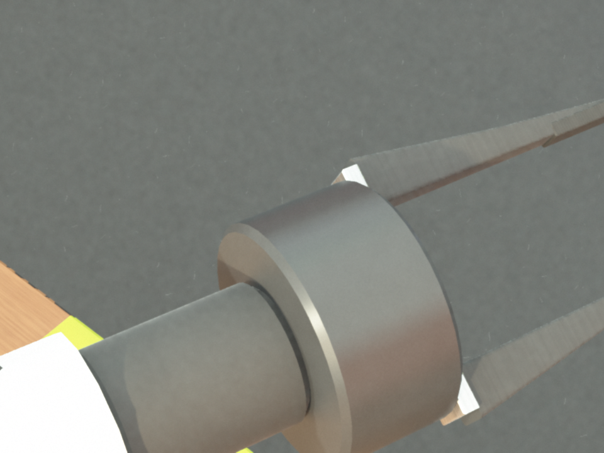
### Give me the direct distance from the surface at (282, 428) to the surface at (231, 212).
130.2 cm

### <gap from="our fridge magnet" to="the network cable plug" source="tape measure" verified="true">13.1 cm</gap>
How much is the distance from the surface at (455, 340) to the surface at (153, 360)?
8.8 cm

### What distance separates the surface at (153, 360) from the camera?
40.7 cm

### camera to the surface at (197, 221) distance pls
171.5 cm

